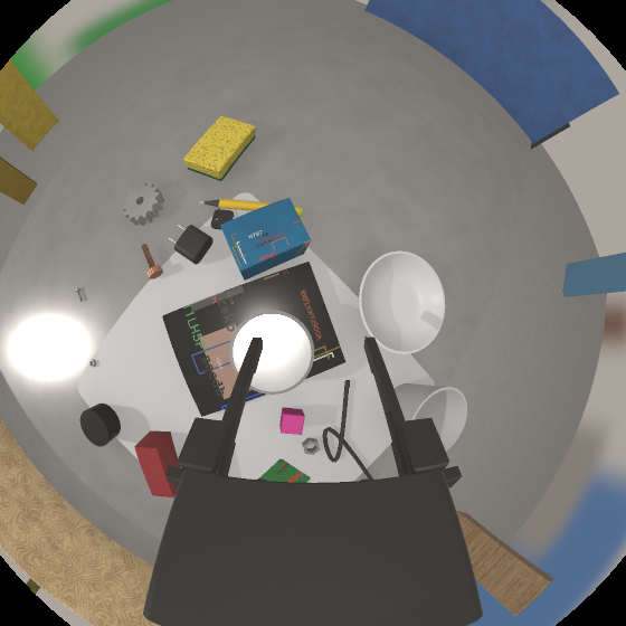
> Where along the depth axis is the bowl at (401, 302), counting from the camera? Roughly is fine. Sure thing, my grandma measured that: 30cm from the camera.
30cm
